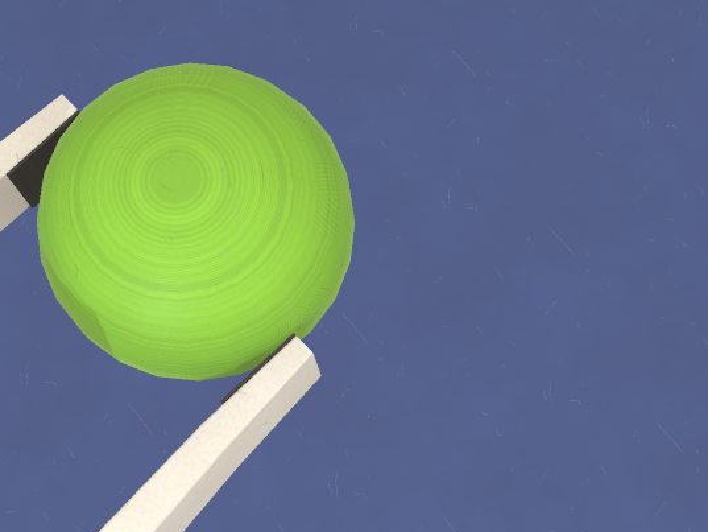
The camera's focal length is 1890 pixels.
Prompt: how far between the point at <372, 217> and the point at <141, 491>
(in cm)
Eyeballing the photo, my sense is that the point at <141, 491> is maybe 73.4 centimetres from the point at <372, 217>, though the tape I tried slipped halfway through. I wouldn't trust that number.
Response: 97.5 centimeters

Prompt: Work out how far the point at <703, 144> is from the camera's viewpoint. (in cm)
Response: 136 centimeters

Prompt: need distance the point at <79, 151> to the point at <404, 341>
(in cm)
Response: 93.7 centimeters

